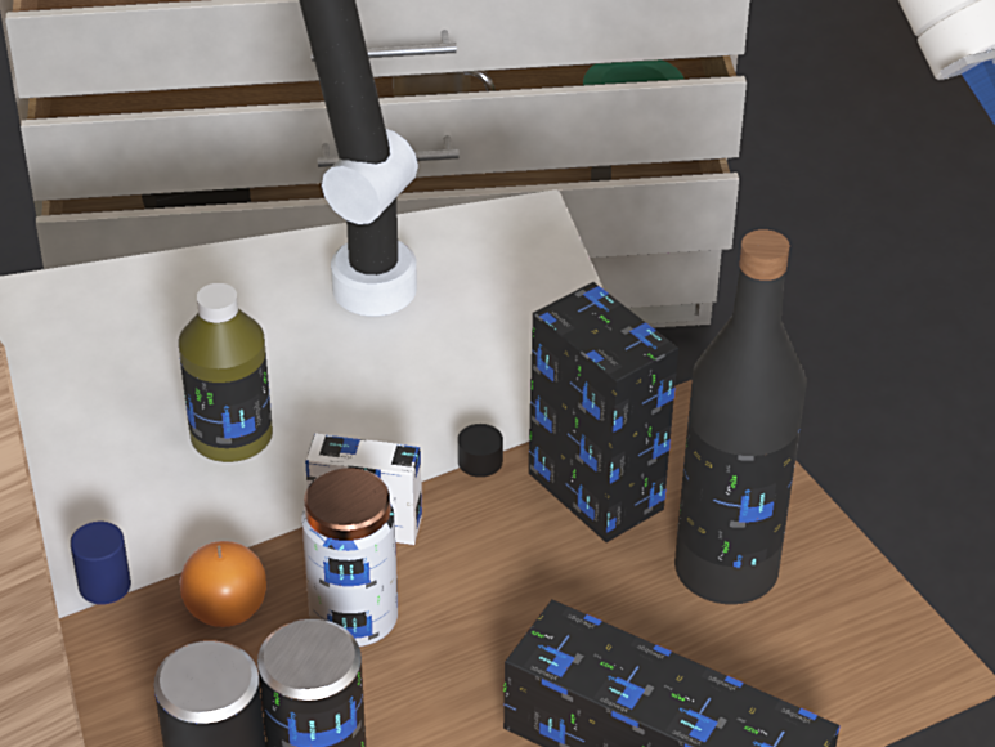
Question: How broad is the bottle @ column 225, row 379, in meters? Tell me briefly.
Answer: The width across the bottle @ column 225, row 379 works out to 0.07m.

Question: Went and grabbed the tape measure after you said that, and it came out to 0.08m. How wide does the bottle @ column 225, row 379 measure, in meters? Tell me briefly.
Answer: The bottle @ column 225, row 379 measures 0.08m across.

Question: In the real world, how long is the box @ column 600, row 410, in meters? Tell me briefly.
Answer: The longest visible dimension of the box @ column 600, row 410 is 0.23m.

